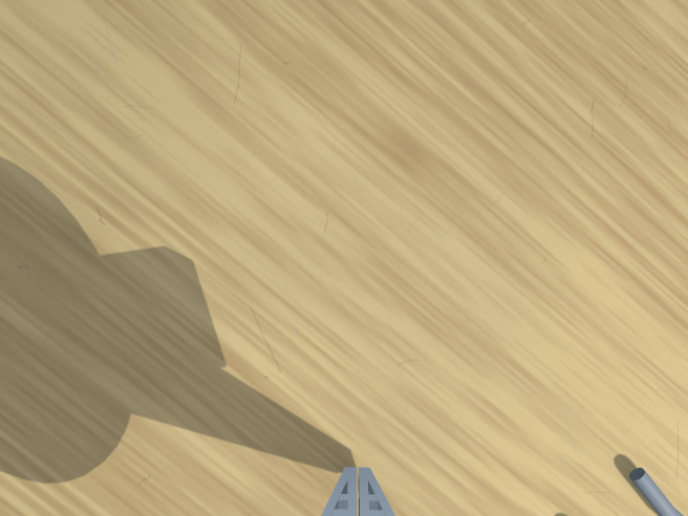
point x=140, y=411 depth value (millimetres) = 148
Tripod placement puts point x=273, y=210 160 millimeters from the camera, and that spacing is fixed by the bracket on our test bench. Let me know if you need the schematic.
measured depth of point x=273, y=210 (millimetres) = 160
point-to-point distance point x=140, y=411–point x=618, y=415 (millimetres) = 148
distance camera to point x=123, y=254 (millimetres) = 153
